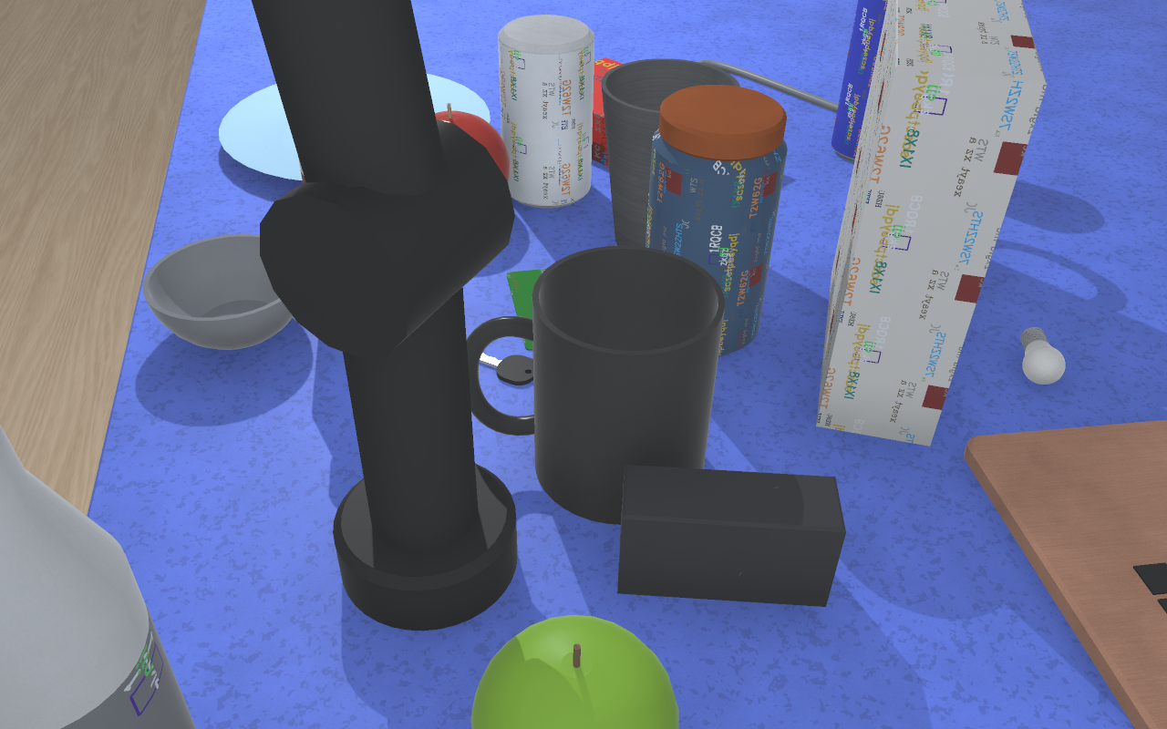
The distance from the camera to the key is 57.2 cm.
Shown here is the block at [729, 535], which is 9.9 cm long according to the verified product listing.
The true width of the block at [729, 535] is 6.2 cm.
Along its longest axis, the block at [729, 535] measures 9.9 cm.
